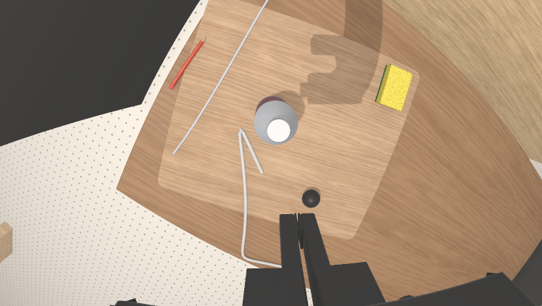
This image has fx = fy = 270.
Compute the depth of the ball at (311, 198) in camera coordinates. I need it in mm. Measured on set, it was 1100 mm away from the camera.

1100 mm

